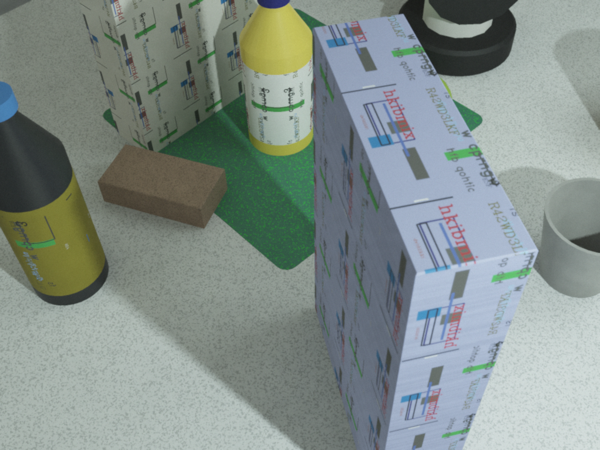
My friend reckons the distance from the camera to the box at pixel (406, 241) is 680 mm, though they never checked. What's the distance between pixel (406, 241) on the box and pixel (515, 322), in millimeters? 342 mm.
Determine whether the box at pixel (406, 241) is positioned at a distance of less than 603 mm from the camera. Yes.
